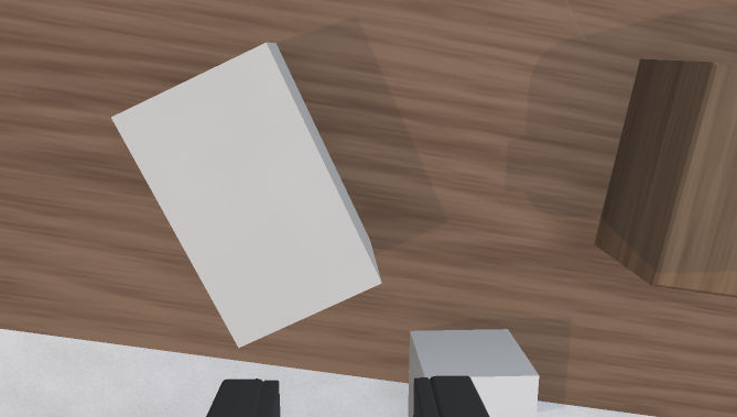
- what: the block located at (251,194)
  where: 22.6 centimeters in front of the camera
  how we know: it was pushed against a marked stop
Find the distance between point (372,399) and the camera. 30.7 centimeters
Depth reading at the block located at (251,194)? 22.6 centimeters
